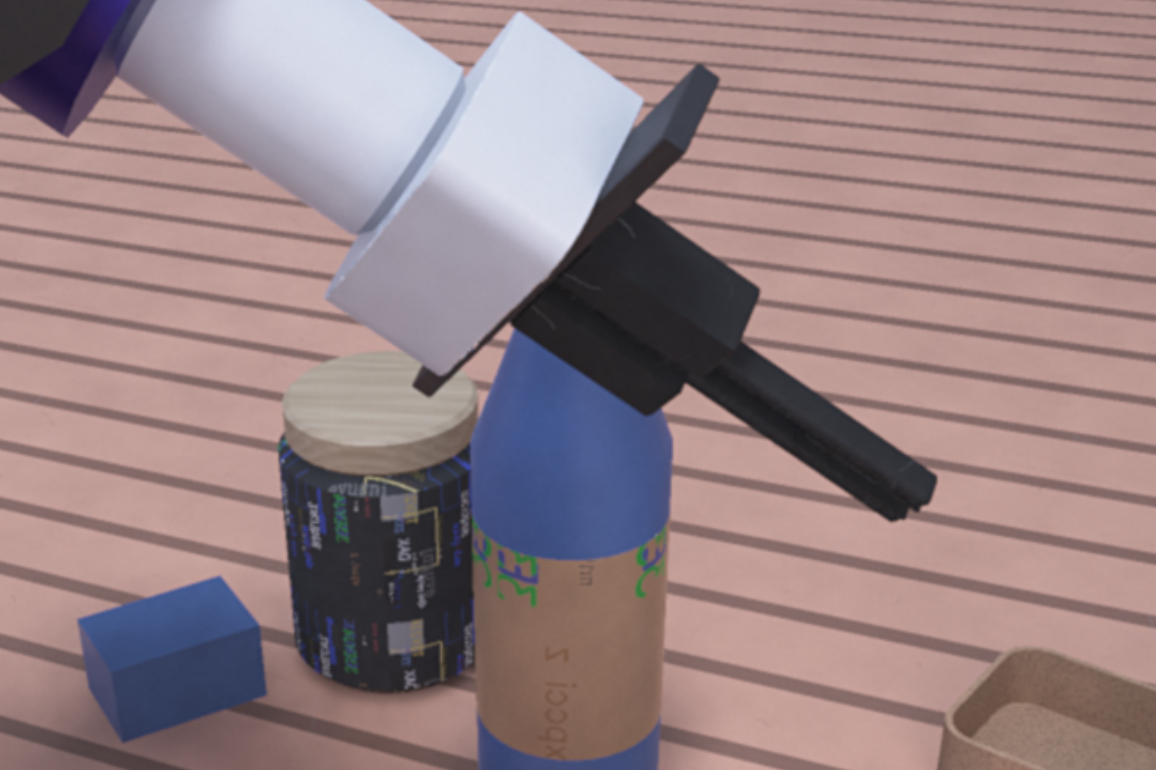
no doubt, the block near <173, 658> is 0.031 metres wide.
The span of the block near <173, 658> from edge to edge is 0.031 metres.
